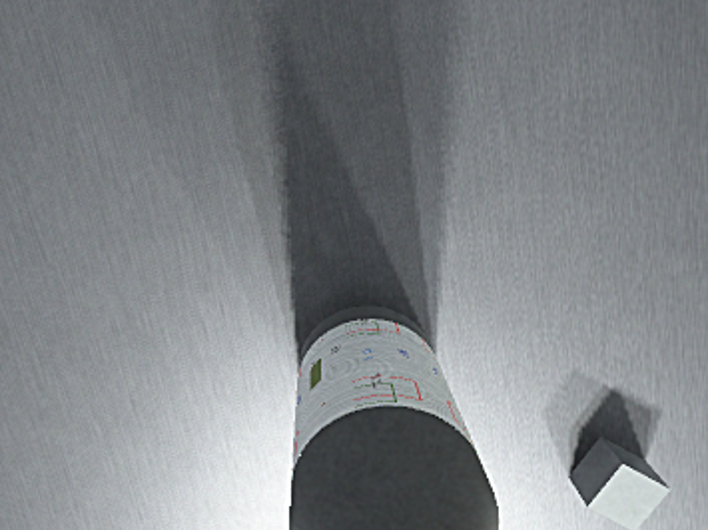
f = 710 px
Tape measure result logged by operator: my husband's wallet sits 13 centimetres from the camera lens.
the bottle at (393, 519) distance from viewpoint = 14.2 centimetres
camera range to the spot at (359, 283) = 25 centimetres
